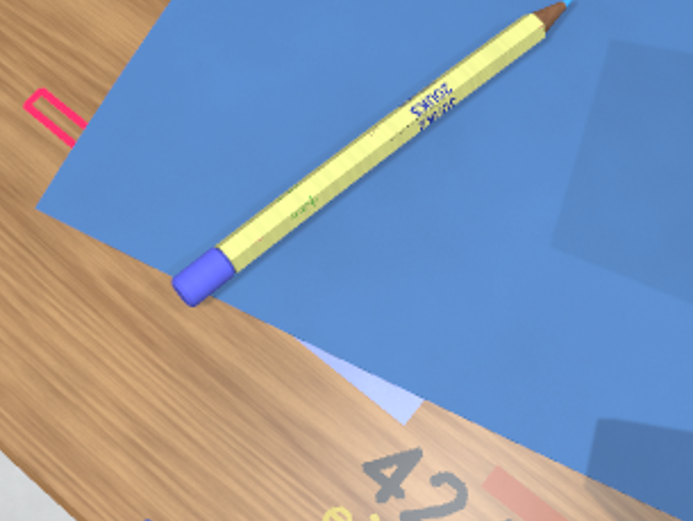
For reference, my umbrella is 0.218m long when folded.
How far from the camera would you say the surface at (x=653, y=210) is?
The surface at (x=653, y=210) sits about 0.261m away.
